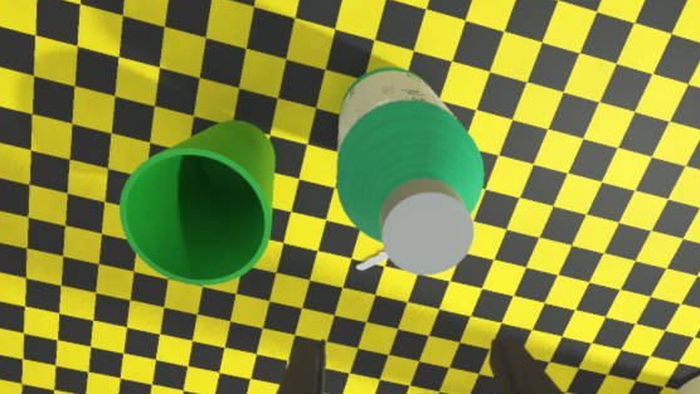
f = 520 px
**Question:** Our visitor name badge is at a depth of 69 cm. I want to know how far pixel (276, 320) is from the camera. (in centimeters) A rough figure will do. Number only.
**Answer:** 38

